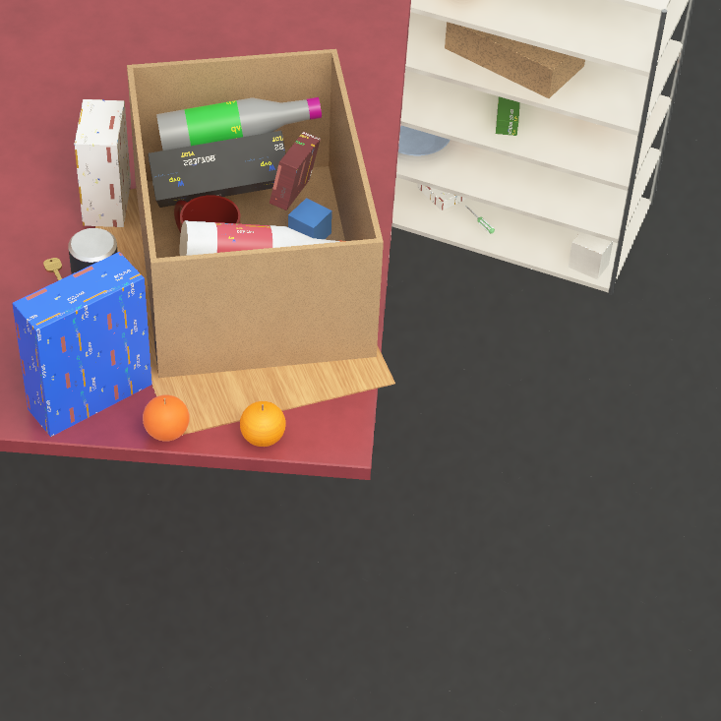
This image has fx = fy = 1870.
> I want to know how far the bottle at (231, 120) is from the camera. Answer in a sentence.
The z-distance from the camera to the bottle at (231, 120) is 2.63 metres.
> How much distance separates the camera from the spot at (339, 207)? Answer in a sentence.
In camera coordinates, the spot at (339, 207) has a depth of 2.75 metres.
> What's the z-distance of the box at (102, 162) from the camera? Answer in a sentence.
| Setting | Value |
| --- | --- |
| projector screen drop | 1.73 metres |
The camera sees the box at (102, 162) at a depth of 2.64 metres.
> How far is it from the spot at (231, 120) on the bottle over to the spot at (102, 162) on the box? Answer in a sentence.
Measured point to point, the spot at (231, 120) on the bottle and the spot at (102, 162) on the box are 0.19 metres apart.
